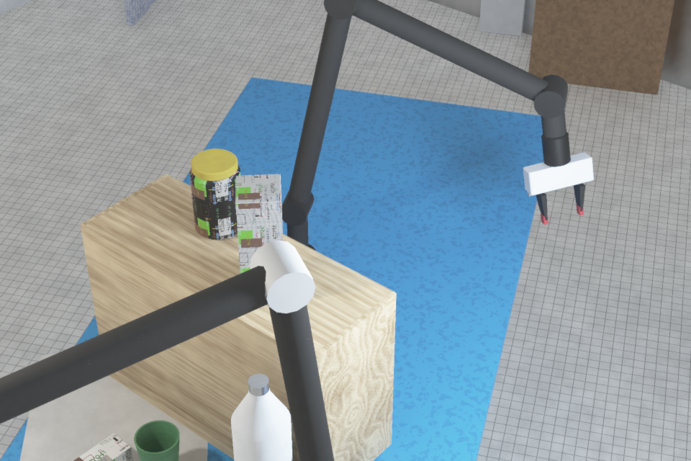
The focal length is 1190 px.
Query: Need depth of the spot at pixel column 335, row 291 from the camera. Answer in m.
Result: 1.83 m.
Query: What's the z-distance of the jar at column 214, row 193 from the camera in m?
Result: 1.87 m.
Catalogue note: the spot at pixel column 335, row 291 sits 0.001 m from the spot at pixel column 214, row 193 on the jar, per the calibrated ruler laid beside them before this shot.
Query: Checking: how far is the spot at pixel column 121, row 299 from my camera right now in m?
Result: 1.99 m.
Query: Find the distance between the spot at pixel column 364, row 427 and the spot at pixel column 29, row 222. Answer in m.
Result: 2.17 m.
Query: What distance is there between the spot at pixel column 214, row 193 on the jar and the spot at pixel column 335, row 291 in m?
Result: 0.001 m can't be right. It looks like about 0.25 m.
